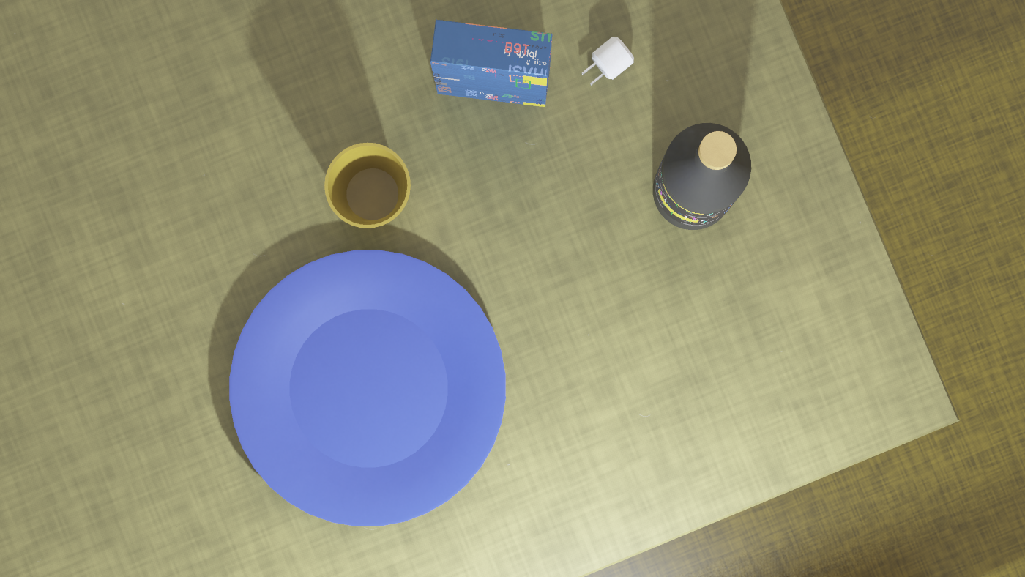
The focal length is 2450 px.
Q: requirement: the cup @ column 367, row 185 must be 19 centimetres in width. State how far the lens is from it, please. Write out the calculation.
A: Real span: about 7.8 cm
Endpoints: (337, 215), (397, 155)
Span in the image = sqrt((397 - 337)^2 + (215 - 155)^2) = 85 px
Depth = focal length * real span / span in the image = 2450 * 7.8 / 85 = 224.8 cm
